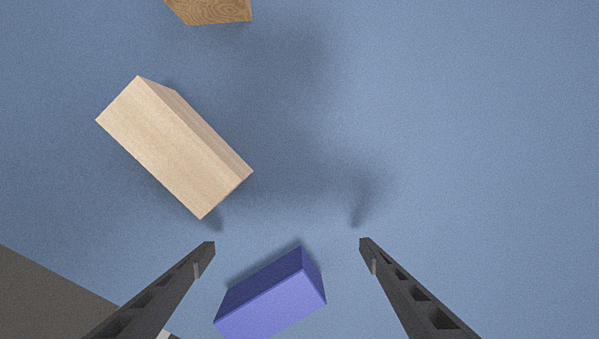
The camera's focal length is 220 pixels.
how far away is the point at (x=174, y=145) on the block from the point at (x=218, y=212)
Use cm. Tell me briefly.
5.7 cm

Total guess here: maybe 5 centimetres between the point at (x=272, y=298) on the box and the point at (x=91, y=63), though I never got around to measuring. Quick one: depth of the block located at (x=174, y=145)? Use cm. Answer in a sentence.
It's 10.7 cm away.

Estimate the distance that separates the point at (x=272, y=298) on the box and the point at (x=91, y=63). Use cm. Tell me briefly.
Close to 17.6 cm.

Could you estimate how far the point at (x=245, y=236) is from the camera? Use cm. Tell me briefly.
Roughly 14.8 cm.

